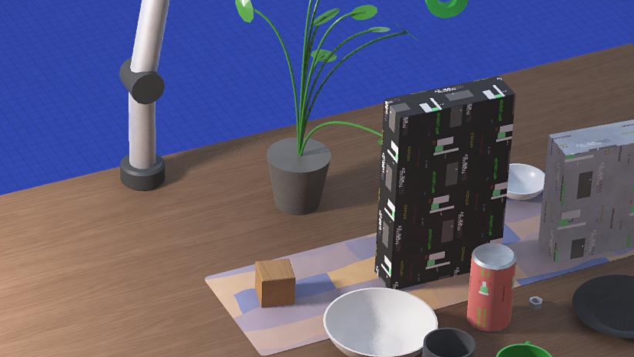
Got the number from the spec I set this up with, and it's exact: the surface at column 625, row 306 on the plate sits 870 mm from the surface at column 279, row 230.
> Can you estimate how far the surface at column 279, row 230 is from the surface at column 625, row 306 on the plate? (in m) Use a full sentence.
The surface at column 625, row 306 on the plate and the surface at column 279, row 230 are 0.87m apart.
